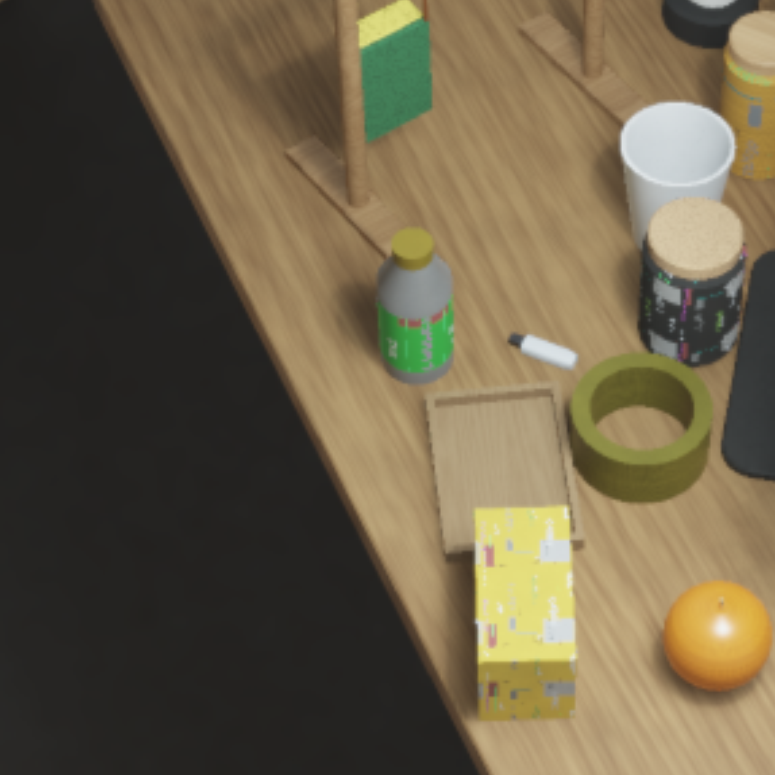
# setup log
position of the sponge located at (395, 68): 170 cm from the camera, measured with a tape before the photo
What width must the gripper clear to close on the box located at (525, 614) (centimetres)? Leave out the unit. 5
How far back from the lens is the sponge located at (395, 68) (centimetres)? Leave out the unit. 170
